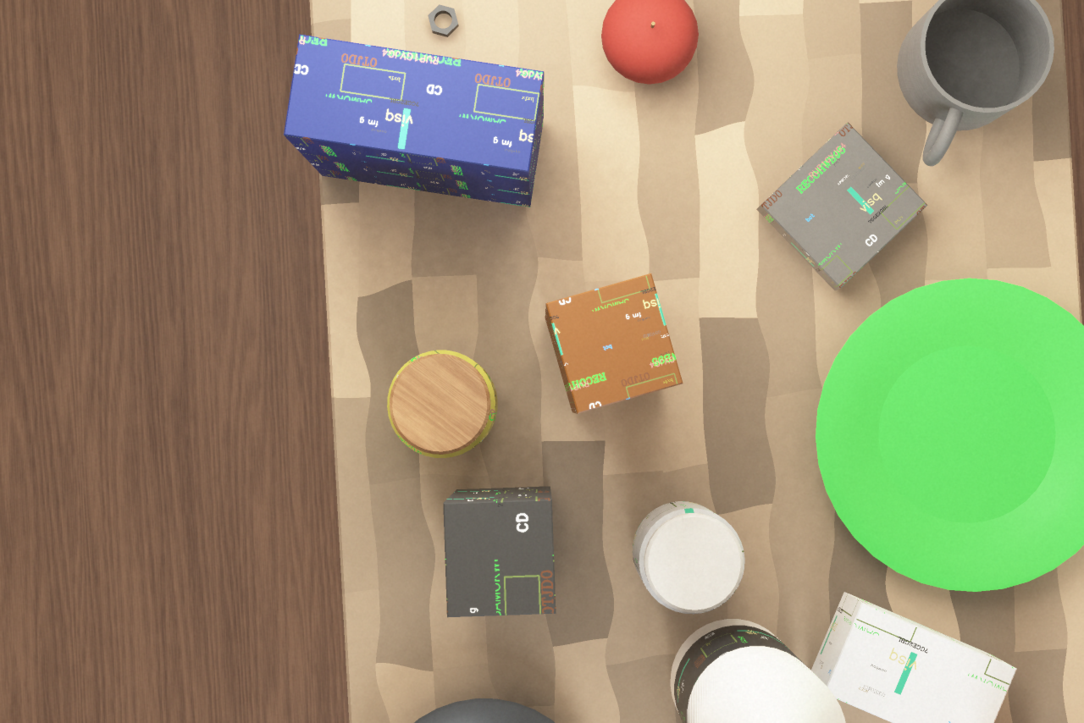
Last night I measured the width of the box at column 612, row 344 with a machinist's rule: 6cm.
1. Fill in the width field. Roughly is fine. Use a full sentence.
Edge to edge, the box at column 612, row 344 spans 6cm.
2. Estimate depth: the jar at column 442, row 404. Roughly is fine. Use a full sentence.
The depth of the jar at column 442, row 404 is 112cm.
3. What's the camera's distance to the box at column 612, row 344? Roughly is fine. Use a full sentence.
The depth of the box at column 612, row 344 is 103cm.
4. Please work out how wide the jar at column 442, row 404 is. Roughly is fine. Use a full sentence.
The jar at column 442, row 404 has a width of 6cm.
